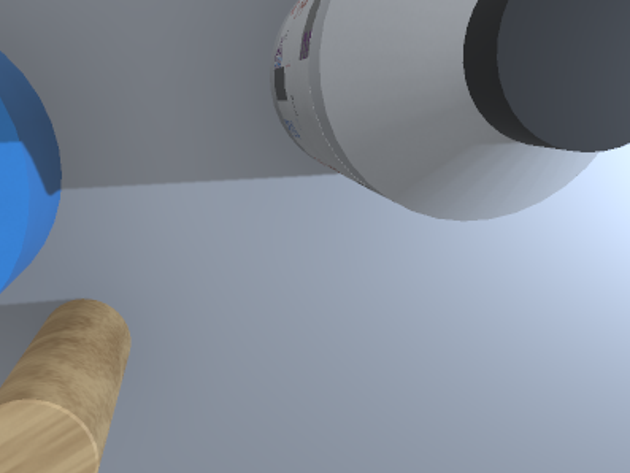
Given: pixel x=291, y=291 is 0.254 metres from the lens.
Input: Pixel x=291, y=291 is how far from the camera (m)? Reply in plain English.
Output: The camera is 0.254 metres from pixel x=291, y=291.
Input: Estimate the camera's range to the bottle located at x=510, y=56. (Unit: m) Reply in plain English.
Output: The camera is 0.104 metres from the bottle located at x=510, y=56.
